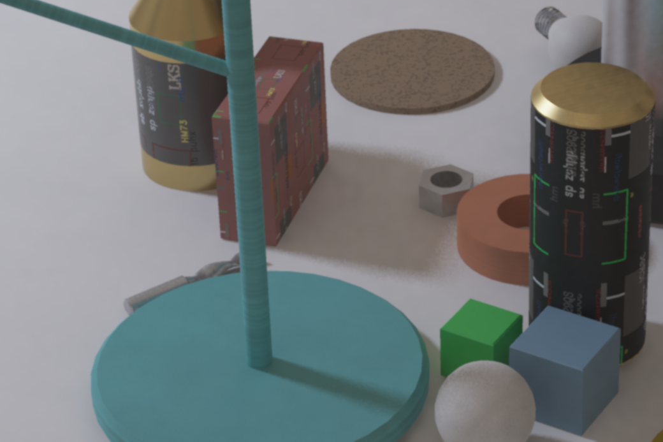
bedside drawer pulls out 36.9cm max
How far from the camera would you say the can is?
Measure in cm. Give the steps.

Real size ≈ 11.2 cm
Endpoints: (583, 316), (594, 62)
Size in pixels = √((594 − 583)² + (316 − 62)²) = 254 px
Focal length ≈ 2280 px
Depth = focal length × real size ÷ size in pixels = 2280 × 11.2 ÷ 254 = 100.5 cm
